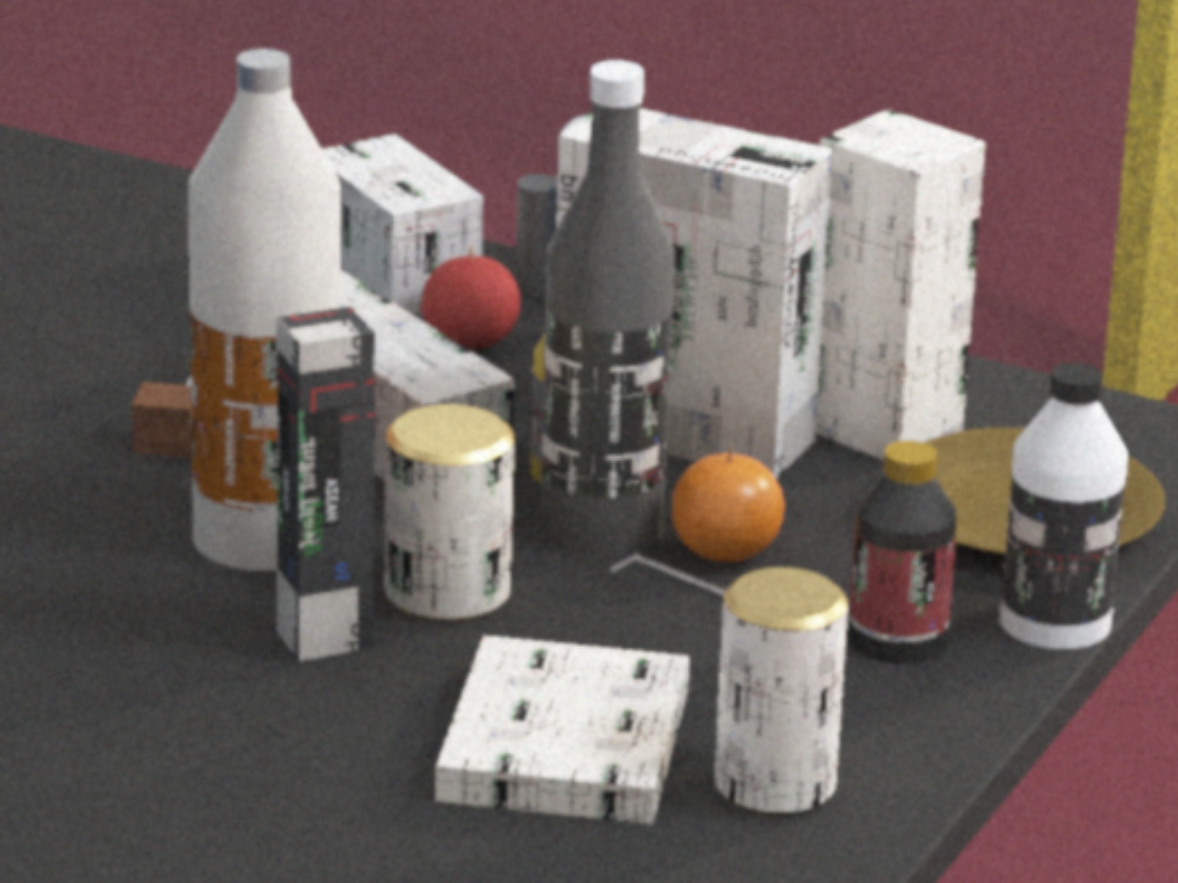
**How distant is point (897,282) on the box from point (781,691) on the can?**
0.45 meters

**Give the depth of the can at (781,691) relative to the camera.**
2.17 meters

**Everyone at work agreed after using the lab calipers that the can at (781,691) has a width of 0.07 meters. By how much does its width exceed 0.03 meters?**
0.04 meters

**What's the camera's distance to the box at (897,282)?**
2.81 meters

